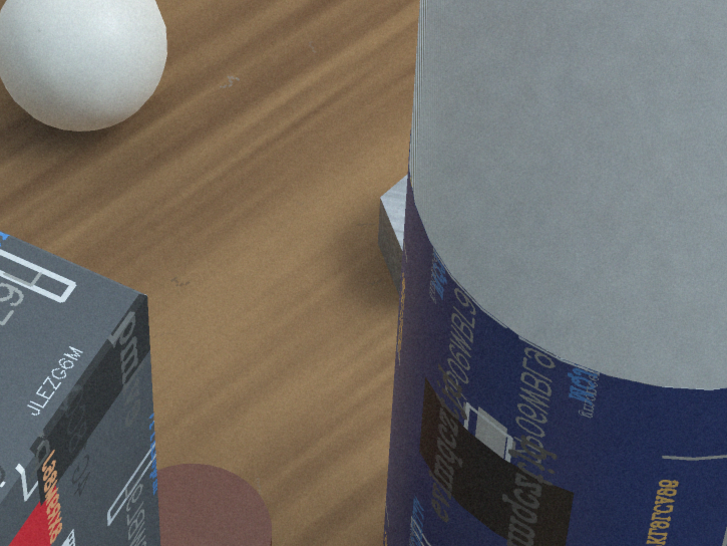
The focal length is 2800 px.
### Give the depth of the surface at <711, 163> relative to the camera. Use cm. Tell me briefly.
That's 38.4 centimeters.

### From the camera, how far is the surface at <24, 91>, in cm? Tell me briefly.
Close to 63.3 centimeters.

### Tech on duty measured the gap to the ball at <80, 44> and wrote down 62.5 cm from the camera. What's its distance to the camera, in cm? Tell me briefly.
The camera is 62.5 centimeters from the ball at <80, 44>.

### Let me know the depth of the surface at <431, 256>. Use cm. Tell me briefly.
The camera is 44.4 centimeters from the surface at <431, 256>.

